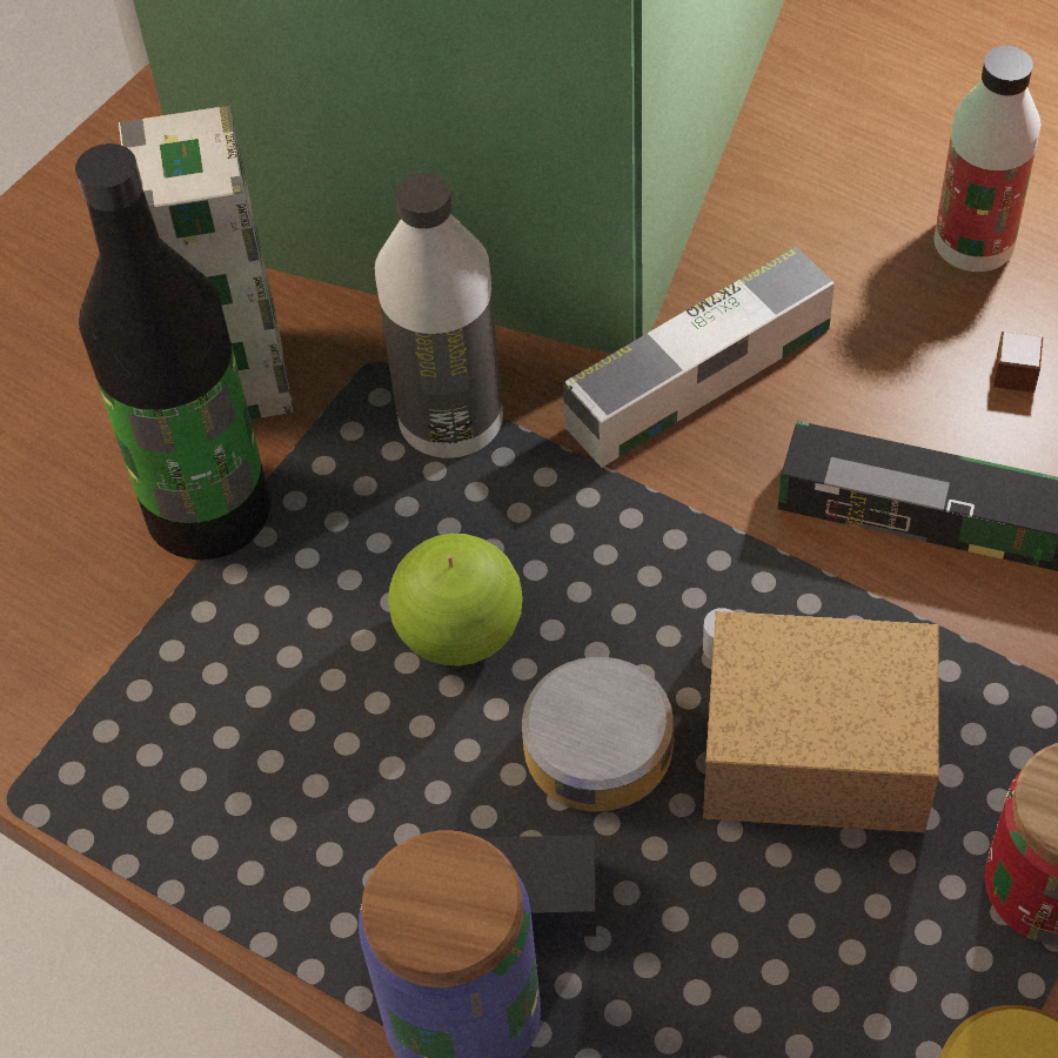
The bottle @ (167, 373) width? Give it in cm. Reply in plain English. roughly 7.5 cm
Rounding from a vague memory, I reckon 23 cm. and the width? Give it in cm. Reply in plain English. Roughly 7.5 cm.
